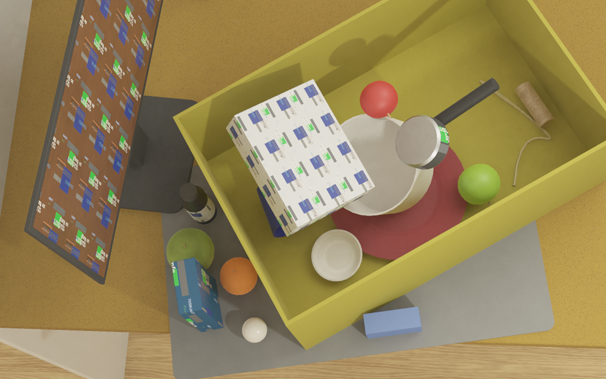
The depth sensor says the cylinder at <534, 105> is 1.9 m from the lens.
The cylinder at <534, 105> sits 1.9 m from the camera.
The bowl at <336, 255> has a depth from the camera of 1.89 m.
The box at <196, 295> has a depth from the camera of 1.75 m.
